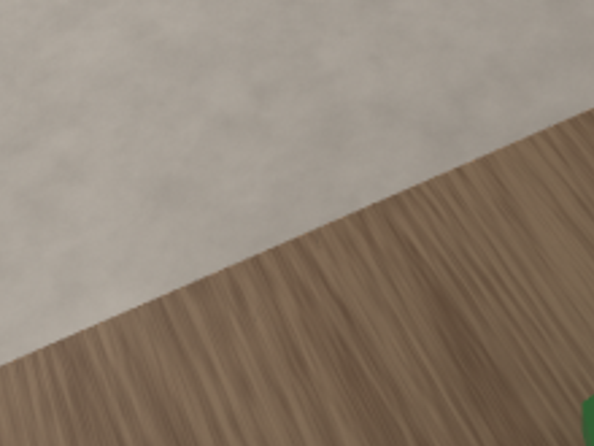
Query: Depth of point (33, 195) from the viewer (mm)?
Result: 1287mm.
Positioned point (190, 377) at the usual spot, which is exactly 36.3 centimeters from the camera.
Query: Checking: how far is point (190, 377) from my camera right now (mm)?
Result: That's given as 363mm.
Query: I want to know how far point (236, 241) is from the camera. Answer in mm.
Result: It's 1192mm away.
